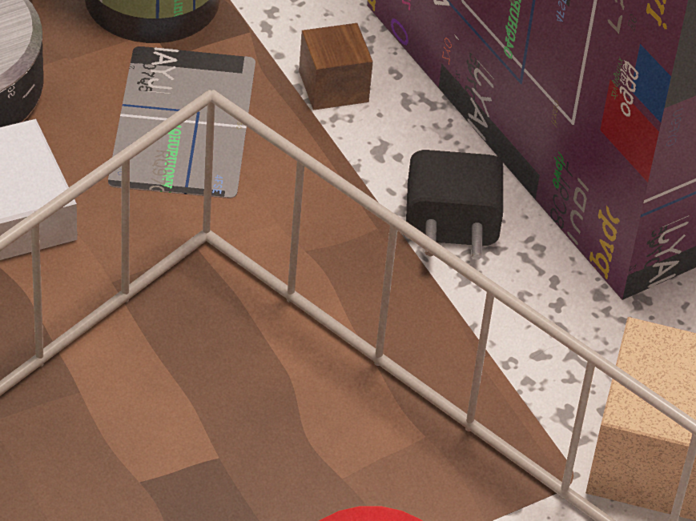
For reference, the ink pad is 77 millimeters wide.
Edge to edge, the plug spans 39 millimeters.
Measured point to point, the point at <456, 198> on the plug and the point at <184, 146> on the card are 124 millimeters apart.
